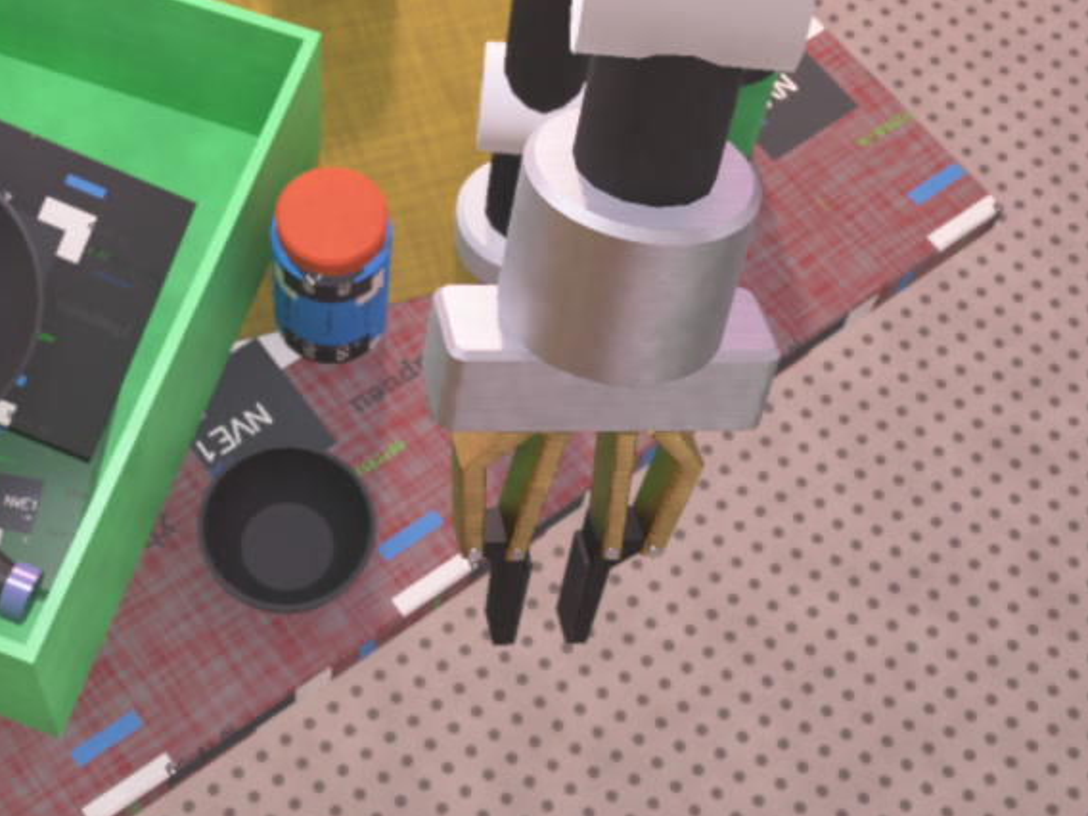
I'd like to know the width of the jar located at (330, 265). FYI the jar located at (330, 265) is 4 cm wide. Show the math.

True size ≈ 4.0 cm (from the question)
Answer: 4.0 cm
